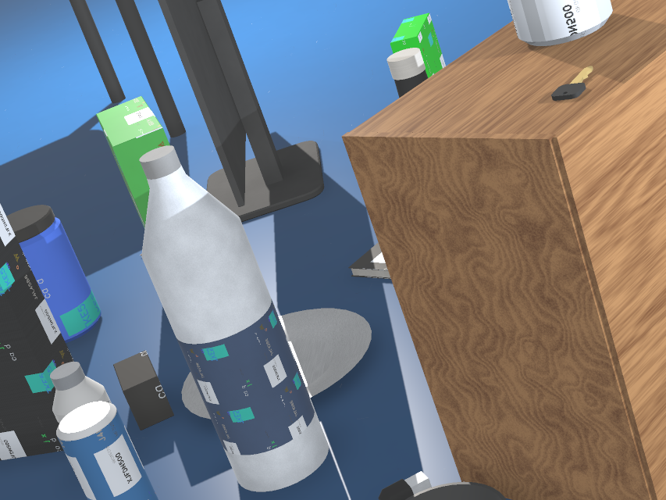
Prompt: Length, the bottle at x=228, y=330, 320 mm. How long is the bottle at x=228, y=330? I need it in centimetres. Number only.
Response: 32

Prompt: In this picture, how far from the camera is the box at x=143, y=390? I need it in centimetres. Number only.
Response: 135.6

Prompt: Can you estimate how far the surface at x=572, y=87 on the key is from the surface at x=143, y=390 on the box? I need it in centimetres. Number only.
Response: 63

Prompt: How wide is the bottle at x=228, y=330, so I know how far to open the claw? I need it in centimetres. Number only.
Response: 8.7

